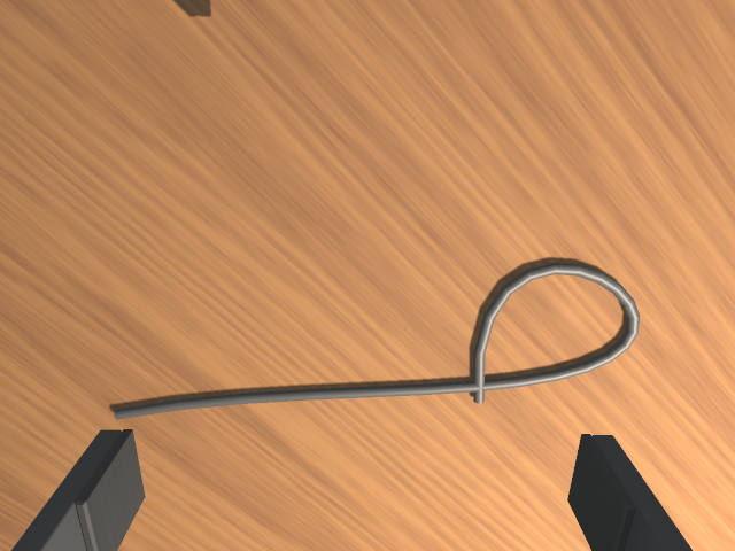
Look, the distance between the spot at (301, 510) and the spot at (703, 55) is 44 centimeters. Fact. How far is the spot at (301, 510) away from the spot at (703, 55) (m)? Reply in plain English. I get 0.44 m.
